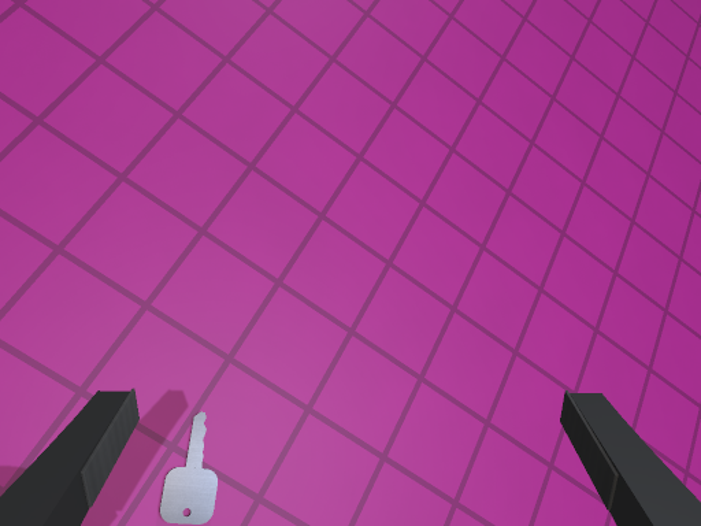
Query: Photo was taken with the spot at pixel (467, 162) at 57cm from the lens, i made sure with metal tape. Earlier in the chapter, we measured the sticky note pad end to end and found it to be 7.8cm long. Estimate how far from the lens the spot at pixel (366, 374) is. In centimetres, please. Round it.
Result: The distance from the camera to the spot at pixel (366, 374) is 47cm.
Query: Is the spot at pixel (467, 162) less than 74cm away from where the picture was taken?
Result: Yes
